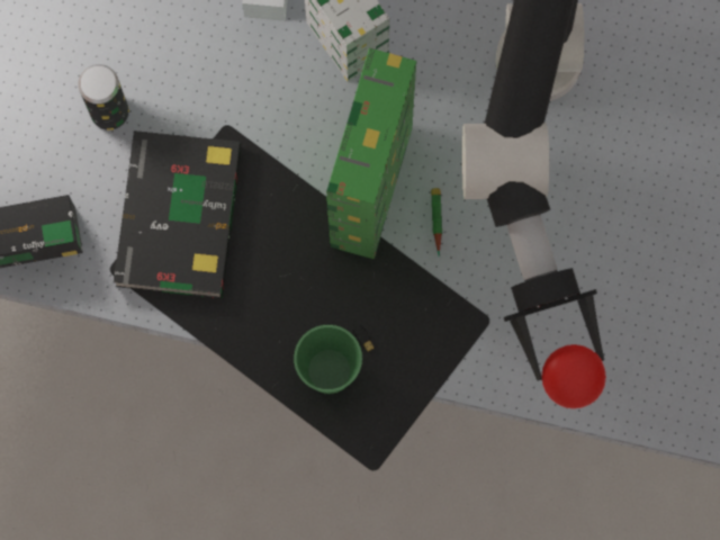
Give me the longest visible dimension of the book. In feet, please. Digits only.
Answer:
0.7
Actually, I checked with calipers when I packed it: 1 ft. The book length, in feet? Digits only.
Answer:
1
